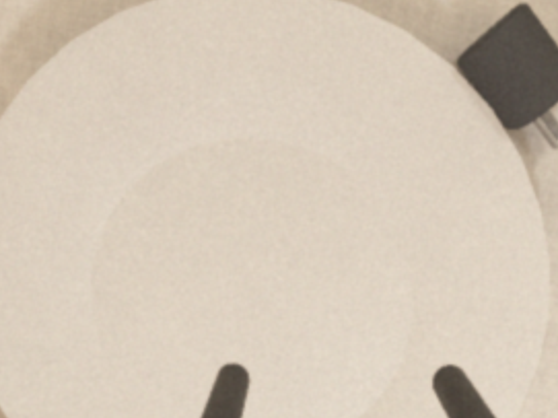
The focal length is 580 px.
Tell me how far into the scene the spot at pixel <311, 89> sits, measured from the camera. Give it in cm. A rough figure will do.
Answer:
24
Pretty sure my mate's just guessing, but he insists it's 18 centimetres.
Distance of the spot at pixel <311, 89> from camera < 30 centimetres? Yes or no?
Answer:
yes
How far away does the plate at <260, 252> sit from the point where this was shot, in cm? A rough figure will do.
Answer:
26
